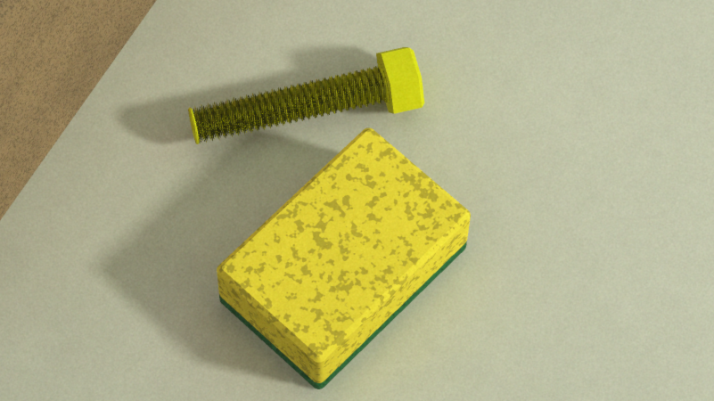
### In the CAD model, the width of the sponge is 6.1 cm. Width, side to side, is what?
Using the given value, 6.1 cm.

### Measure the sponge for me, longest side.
It's 9 cm long.

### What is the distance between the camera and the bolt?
93.3 cm from the camera.

